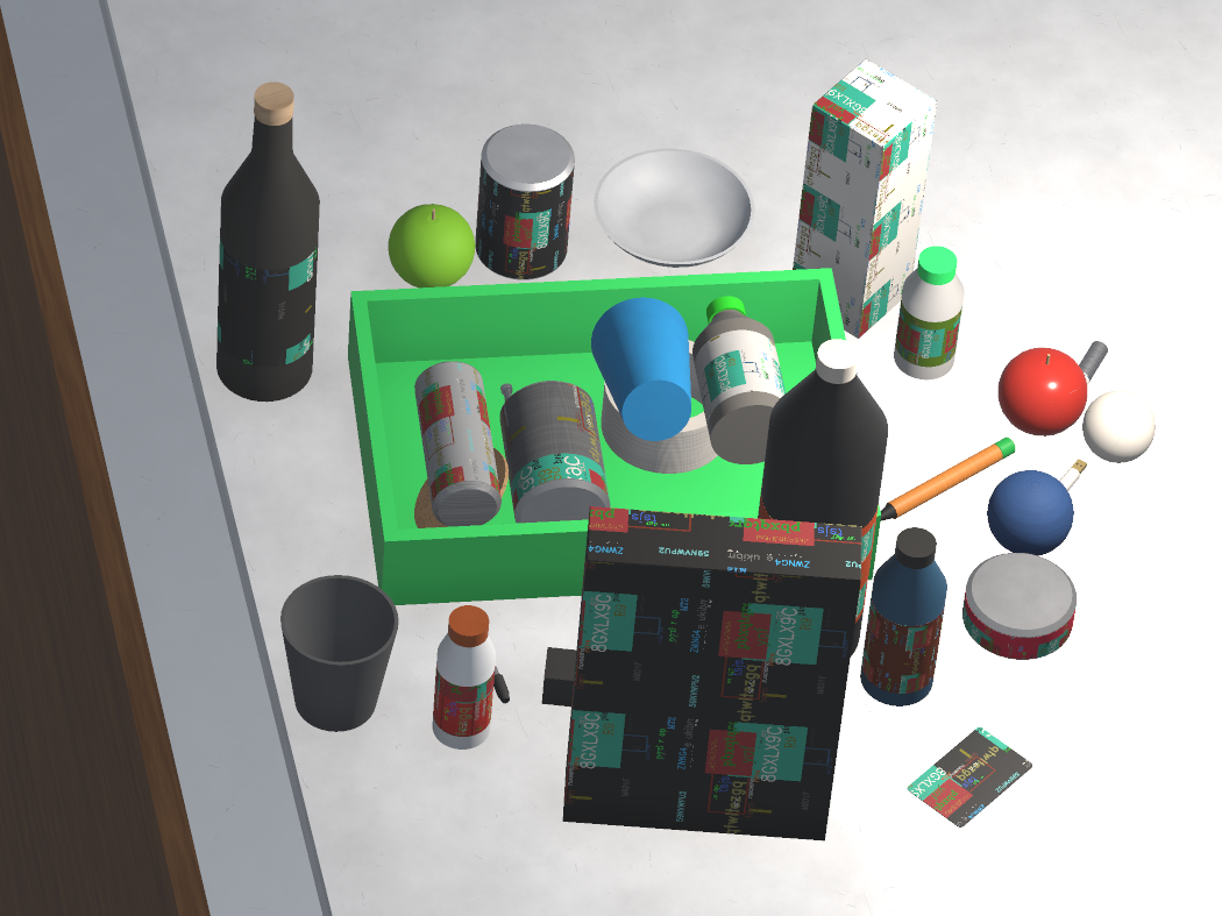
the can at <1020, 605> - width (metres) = 0.08
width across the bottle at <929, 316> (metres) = 0.05
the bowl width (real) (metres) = 0.13
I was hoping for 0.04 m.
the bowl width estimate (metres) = 0.13
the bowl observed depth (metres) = 5.41
